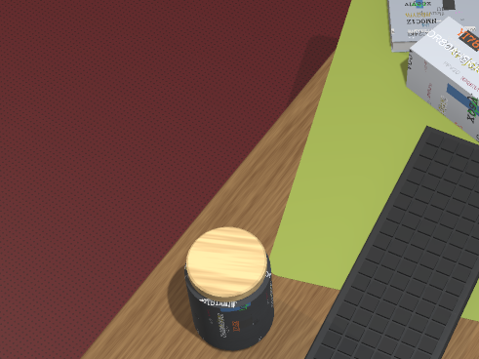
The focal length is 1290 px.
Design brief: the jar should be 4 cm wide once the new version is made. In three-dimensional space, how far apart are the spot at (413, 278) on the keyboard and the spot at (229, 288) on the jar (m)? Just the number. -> 0.23
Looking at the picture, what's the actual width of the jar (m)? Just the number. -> 0.08
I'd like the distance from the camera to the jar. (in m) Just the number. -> 1.28
